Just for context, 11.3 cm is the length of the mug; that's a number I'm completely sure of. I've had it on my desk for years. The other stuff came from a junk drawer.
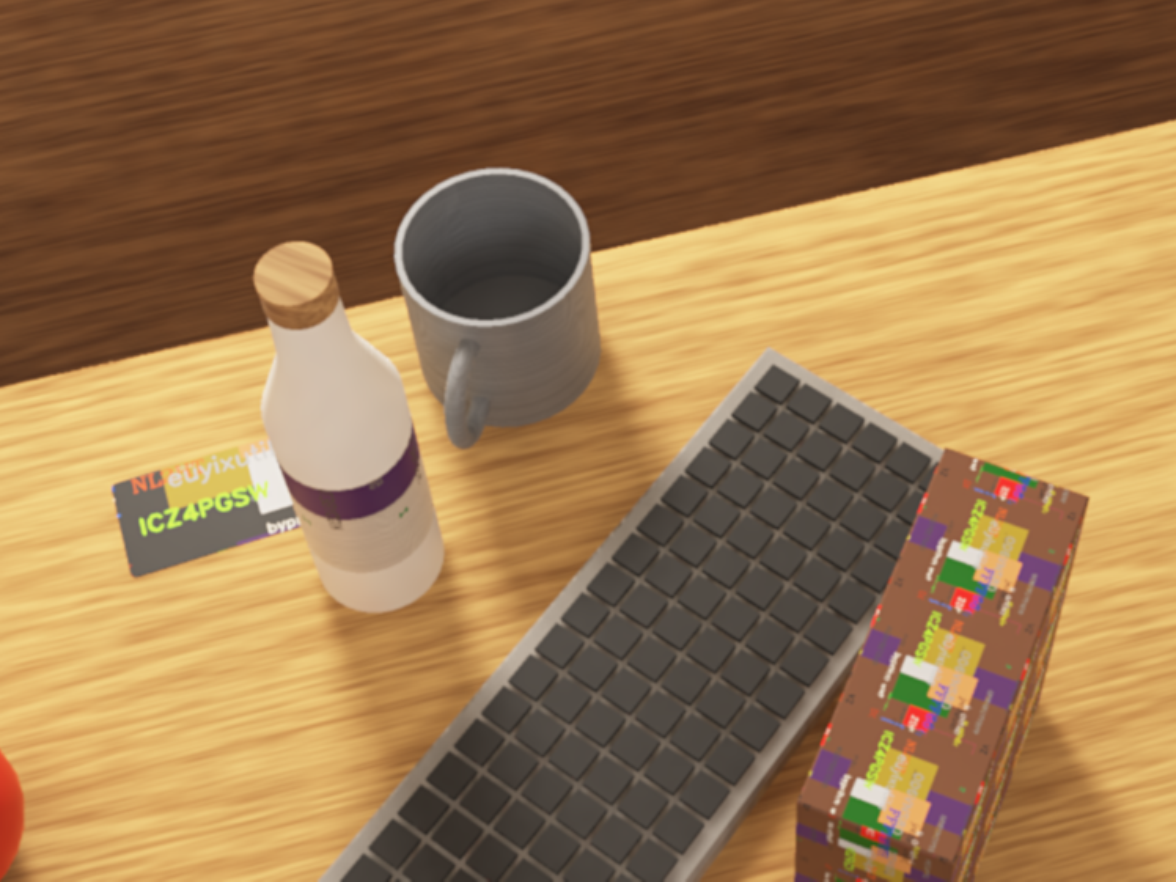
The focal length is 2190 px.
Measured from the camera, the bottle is 81.3 cm away.
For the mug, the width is 8 cm.
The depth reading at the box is 71.5 cm.
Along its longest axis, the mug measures 11.3 cm.
